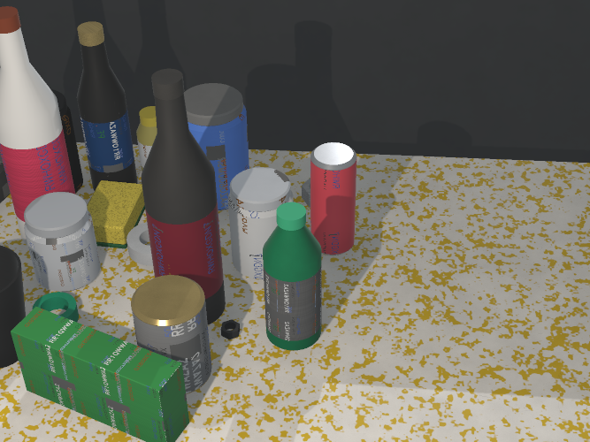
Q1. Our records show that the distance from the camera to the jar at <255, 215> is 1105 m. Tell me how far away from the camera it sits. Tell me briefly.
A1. About 1105 mm, going by the photo. Is 1105 m a typo?

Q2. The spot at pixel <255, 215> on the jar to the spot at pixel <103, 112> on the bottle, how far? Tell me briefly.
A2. Around 256 mm.

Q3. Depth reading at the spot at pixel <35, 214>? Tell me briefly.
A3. Estimated at 1116 mm.

